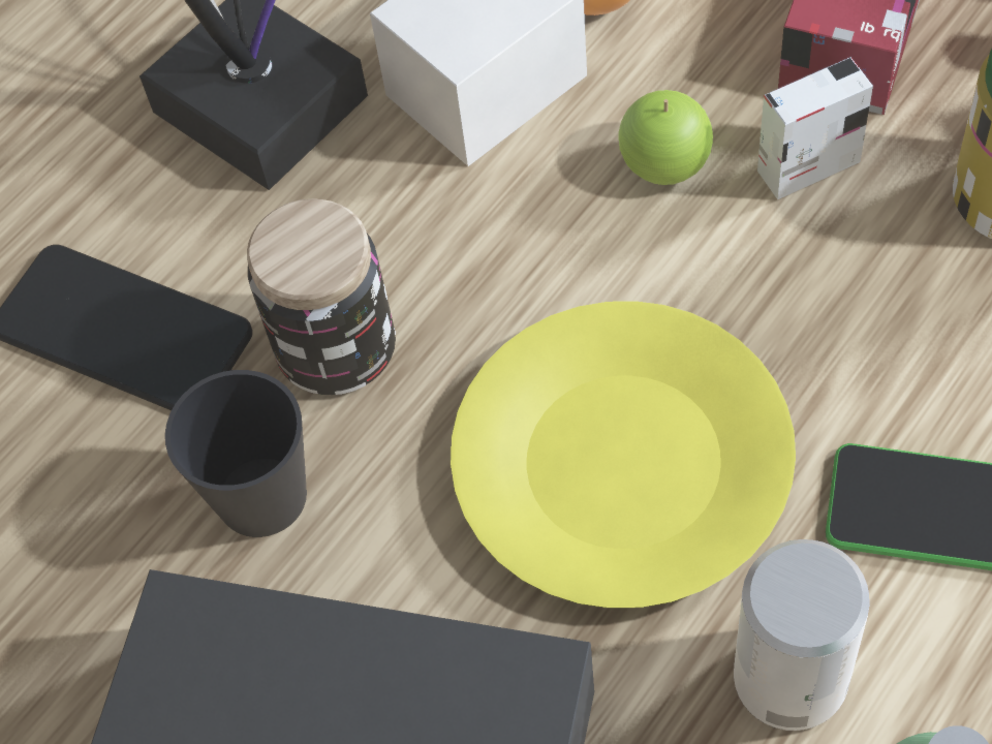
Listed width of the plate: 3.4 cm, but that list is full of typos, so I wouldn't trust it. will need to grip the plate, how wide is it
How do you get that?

Distance ≈ 111.0 cm
Edge pixels: (451, 454), (795, 454)
Span in pixels = 795 - 451 = 344 px
Focal length ≈ 1850 px
Actual span = distance · span in pixels / focal length = 111.0 · 344 / 1850 = 20.6 cm
